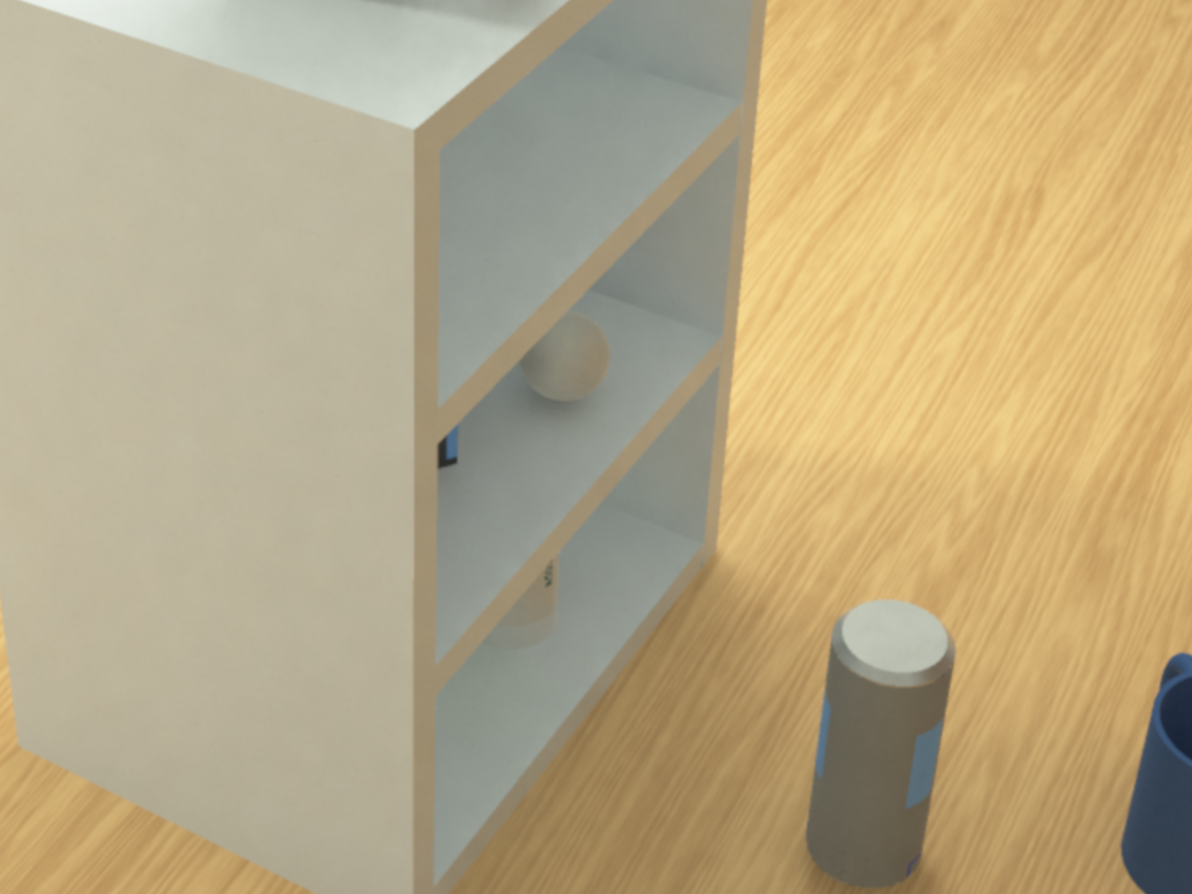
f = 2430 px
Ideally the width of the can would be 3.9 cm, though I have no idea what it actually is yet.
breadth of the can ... 5.2 cm
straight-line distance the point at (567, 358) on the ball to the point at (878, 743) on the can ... 22.1 cm
